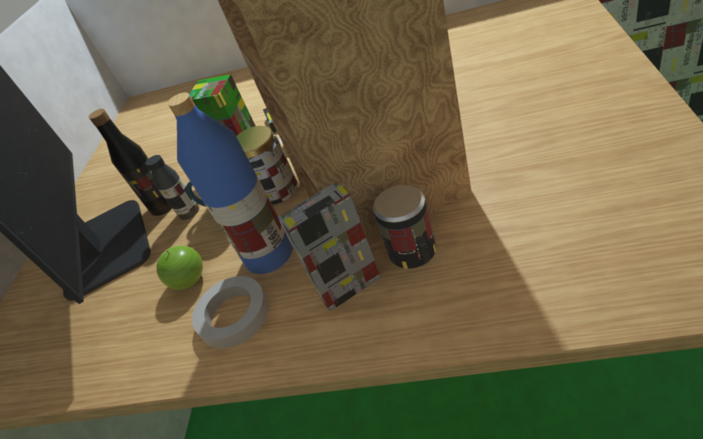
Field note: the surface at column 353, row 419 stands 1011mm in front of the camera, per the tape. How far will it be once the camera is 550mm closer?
461mm
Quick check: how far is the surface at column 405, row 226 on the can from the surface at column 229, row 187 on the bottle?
186mm
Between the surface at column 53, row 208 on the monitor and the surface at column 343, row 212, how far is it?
383mm
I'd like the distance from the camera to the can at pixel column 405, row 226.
509mm
